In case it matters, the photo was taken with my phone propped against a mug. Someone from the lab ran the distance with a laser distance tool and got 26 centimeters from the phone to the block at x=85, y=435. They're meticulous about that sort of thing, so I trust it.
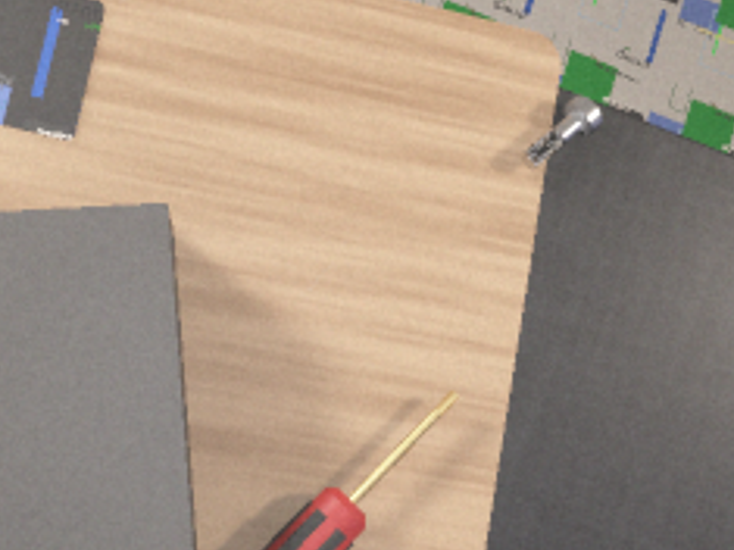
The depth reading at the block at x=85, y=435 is 26 centimeters.
